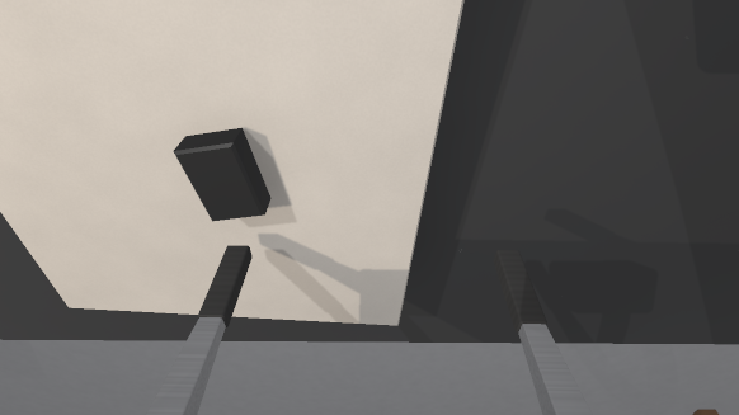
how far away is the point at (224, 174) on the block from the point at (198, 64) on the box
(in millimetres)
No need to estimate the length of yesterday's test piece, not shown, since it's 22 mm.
35
